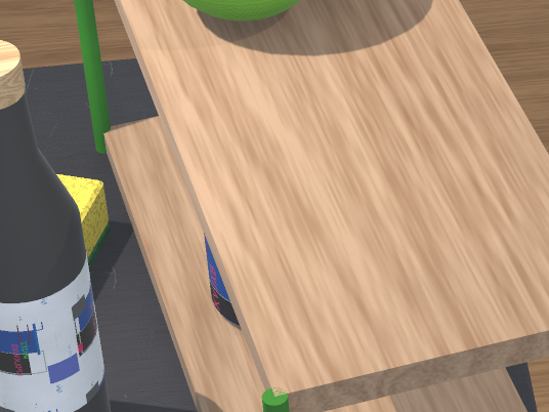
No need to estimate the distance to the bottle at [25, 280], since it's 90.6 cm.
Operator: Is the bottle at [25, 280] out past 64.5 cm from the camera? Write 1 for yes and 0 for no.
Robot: 1
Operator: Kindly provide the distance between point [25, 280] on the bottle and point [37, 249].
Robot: Straight line: 1.3 cm.
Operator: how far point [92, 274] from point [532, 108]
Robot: I get 131.9 cm.
